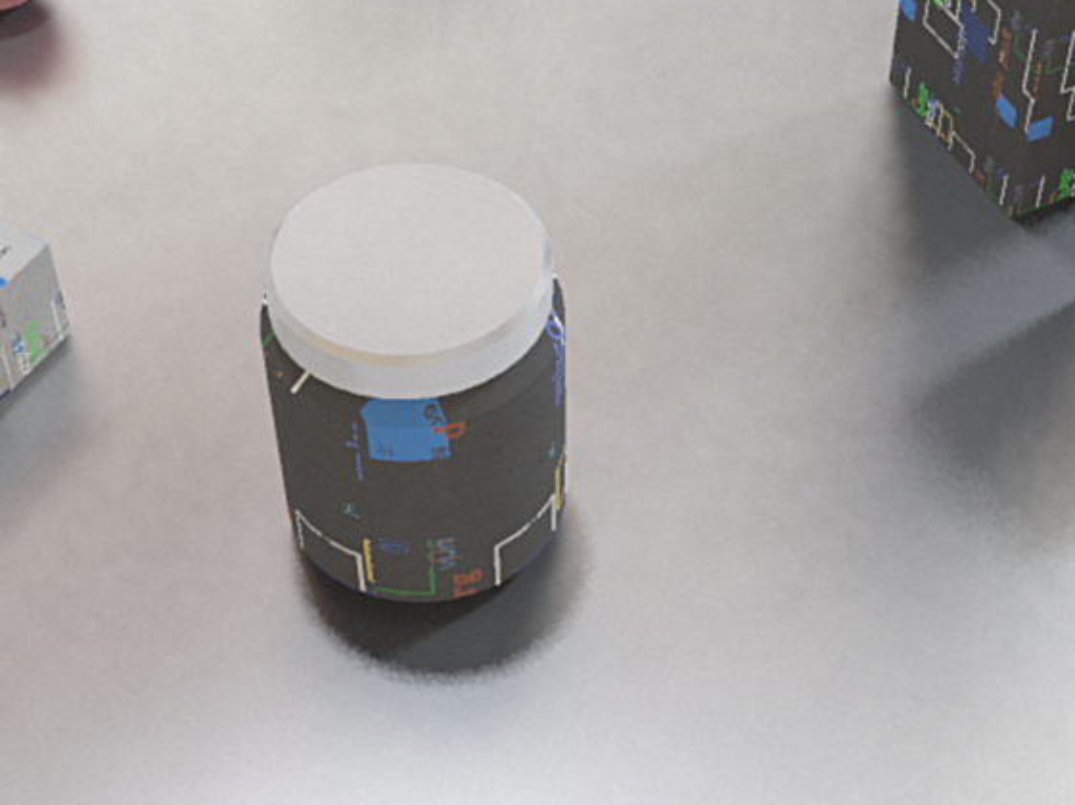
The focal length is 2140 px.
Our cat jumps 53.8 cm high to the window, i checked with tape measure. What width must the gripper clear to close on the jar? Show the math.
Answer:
Depth ≈ 52.2 cm
Edges: (269, 384), (565, 380)
Size in the image = √((565 − 269)² + (384 − 380)²) = 296 px
Actual size = depth × size in the image ÷ focal length = 52.2 × 296 ÷ 2140 = 7.2 cm
